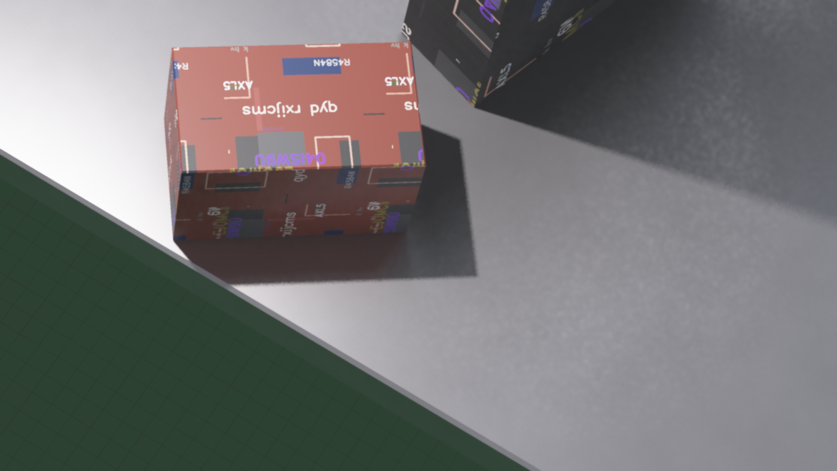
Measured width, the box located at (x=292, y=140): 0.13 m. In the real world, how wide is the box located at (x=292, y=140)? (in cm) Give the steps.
True size ≈ 13.0 cm (from the question)
No estimate is needed, so the answer is 13.0 cm.
